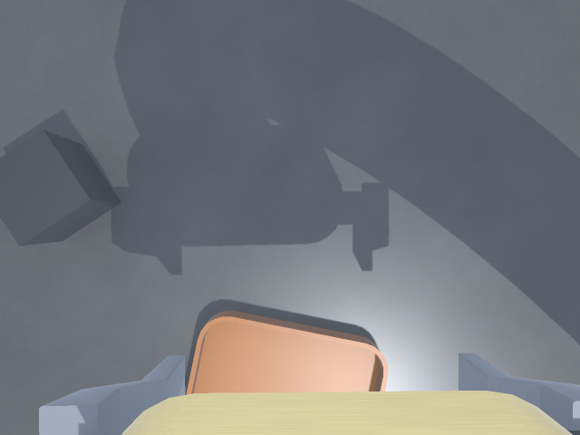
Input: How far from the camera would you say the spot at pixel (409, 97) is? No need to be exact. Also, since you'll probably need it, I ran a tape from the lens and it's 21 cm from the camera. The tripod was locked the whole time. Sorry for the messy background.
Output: 21 cm
